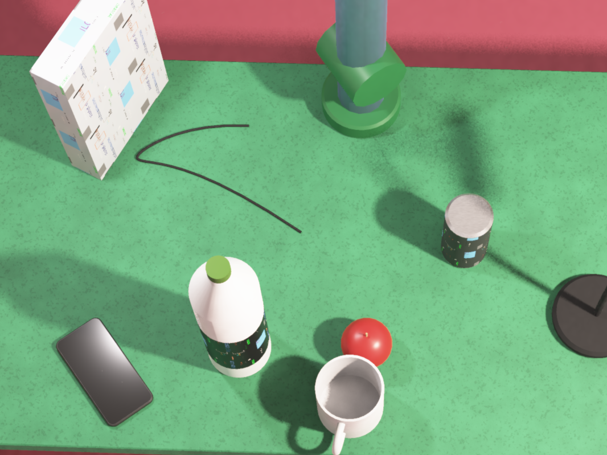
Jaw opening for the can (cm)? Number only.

6

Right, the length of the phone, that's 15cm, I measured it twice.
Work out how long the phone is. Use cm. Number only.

15

